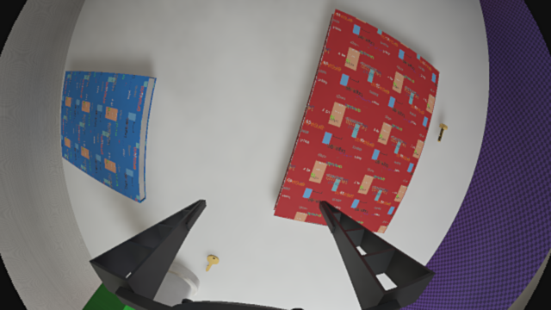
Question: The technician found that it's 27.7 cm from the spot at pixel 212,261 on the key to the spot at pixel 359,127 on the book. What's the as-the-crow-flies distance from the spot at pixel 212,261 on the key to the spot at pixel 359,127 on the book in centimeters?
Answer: 27.7 cm

